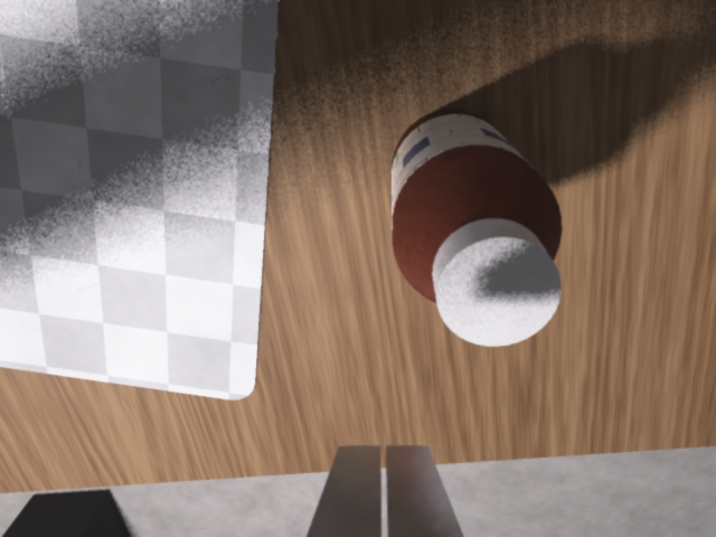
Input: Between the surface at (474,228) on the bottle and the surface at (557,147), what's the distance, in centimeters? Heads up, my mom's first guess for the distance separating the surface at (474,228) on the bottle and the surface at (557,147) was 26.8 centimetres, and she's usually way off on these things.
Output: 12.7 centimetres
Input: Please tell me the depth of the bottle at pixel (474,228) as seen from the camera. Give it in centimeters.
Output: 13.2 centimetres
